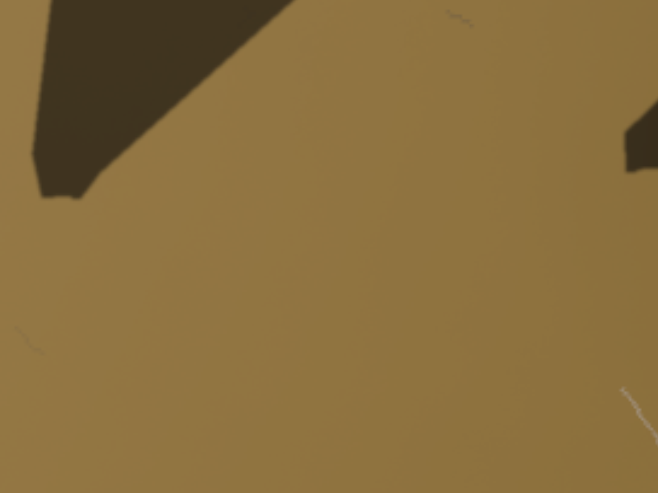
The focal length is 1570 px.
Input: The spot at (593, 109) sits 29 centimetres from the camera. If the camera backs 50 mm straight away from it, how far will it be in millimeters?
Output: It works out to 340 mm.
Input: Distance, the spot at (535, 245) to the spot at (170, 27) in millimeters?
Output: Straight line: 83 mm.
